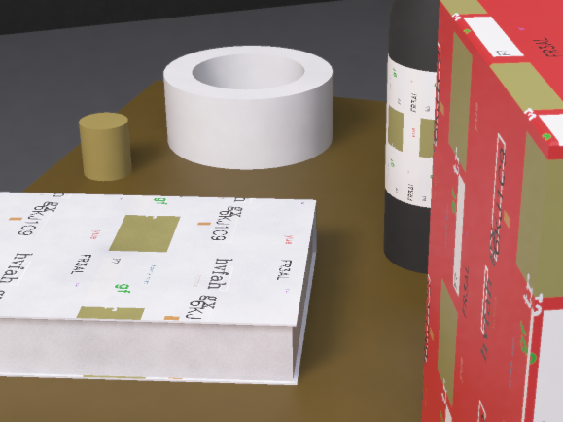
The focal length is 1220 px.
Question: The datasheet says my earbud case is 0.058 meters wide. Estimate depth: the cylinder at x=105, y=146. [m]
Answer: 0.78 meters

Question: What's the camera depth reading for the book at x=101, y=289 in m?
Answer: 0.589 meters

